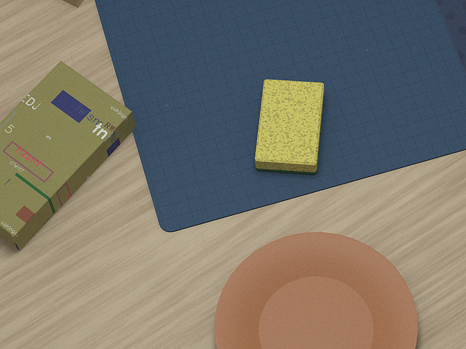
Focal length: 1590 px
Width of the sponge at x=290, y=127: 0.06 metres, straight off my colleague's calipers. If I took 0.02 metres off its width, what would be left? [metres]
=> 0.04 metres
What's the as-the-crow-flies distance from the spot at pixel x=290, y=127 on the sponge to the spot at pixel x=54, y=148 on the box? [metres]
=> 0.23 metres
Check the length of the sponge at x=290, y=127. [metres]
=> 0.09 metres
